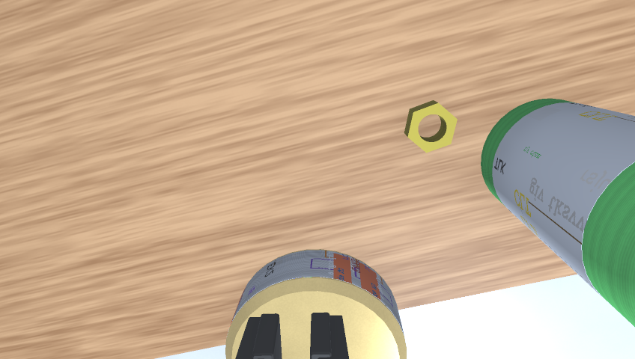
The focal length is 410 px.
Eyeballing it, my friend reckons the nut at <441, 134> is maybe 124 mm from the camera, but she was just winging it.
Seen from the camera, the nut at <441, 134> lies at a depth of 183 mm.
